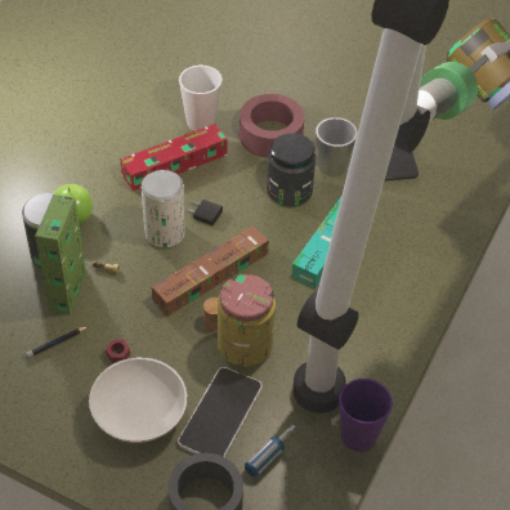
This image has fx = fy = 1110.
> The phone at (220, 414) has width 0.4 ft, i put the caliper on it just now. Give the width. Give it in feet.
0.4
